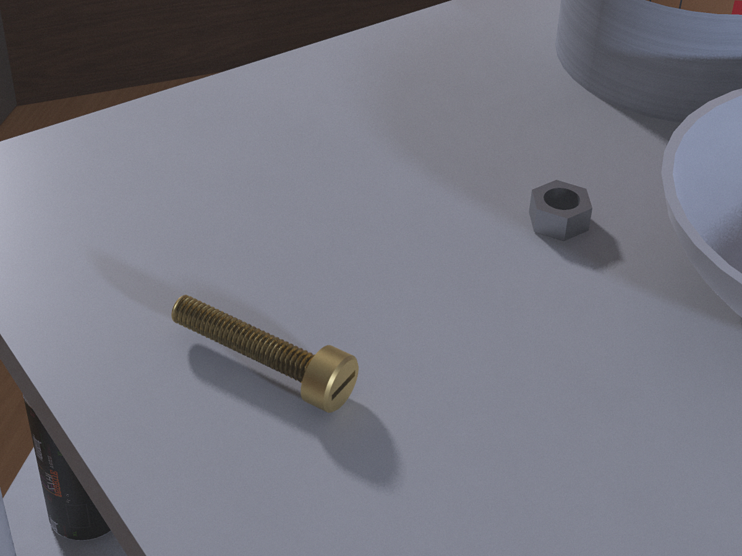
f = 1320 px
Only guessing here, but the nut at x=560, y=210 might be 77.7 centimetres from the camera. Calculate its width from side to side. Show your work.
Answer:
Distance from the camera ≈ 37.7 cm
Edges: (530, 205), (591, 215)
Size in the image = √((591 − 530)² + (215 − 205)²) = 62 px
Real size = distance from the camera × size in the image / focal length = 37.7 × 62 / 1320 = 1.8 cm
